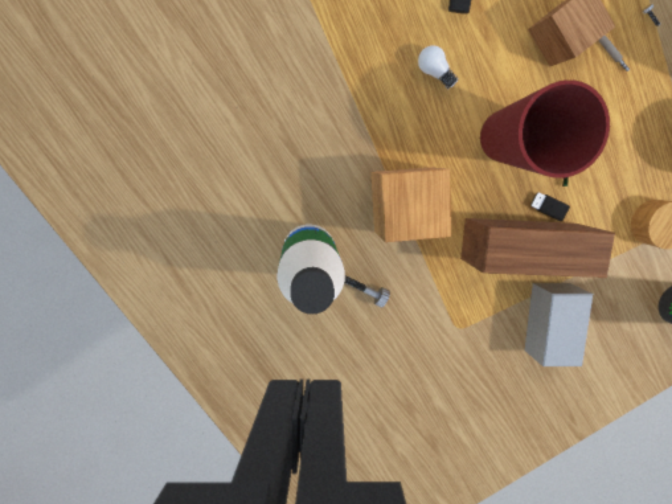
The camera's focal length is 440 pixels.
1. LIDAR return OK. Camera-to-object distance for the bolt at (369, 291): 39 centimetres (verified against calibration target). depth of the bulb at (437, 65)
34.7 centimetres
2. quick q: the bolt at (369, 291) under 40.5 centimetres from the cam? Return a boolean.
true
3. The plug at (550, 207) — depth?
39 centimetres
